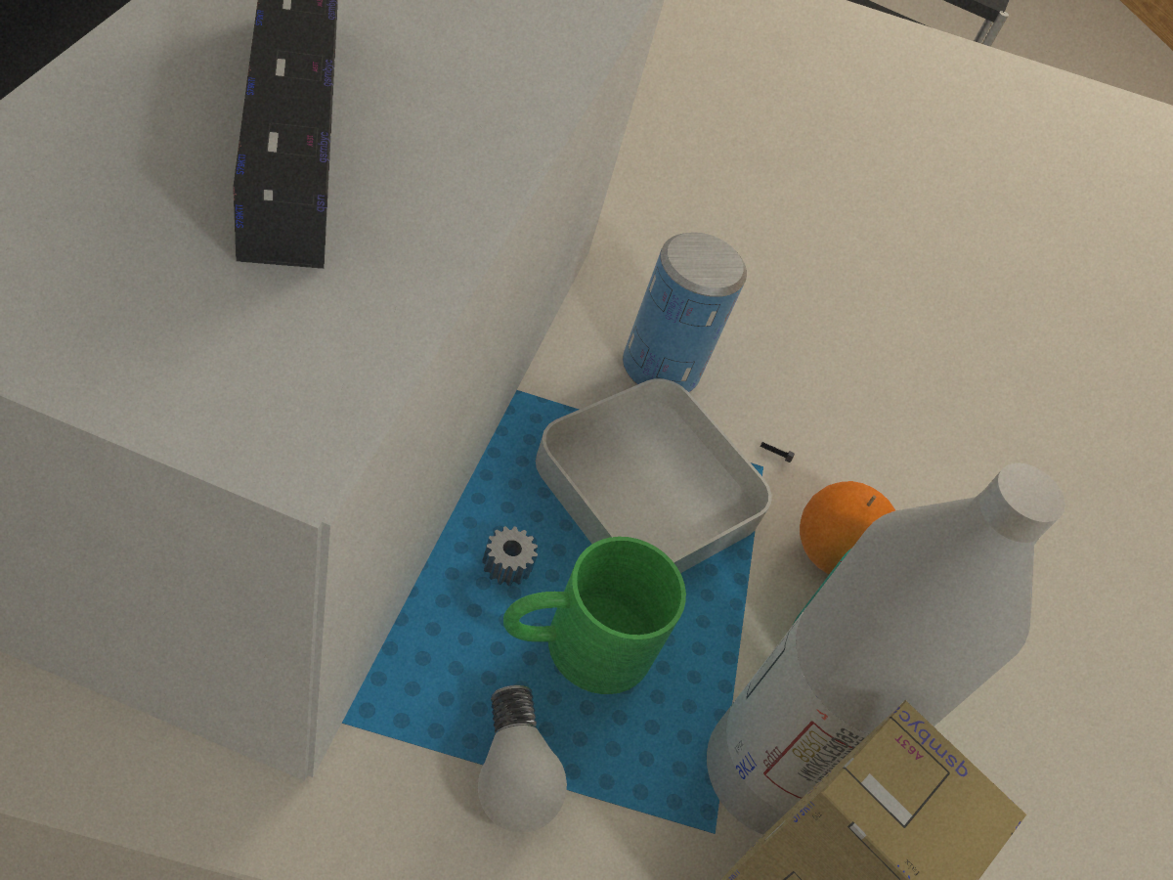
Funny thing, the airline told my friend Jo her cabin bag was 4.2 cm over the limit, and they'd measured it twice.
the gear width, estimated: 3.2 cm
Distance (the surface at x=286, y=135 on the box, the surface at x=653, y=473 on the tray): 41 cm
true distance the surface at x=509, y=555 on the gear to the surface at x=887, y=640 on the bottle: 29.6 cm
